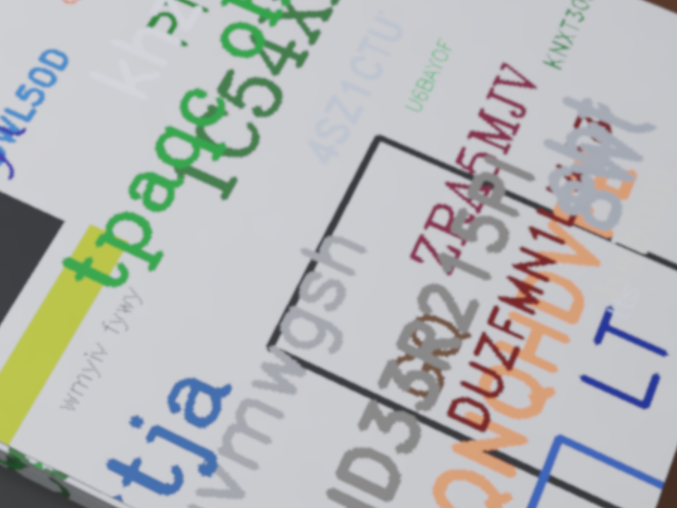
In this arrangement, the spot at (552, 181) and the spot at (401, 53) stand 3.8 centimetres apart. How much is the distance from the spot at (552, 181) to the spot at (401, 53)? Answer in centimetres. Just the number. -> 3.8
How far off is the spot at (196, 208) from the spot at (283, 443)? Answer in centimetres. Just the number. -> 4.6
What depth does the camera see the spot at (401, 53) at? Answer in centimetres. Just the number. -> 29.6
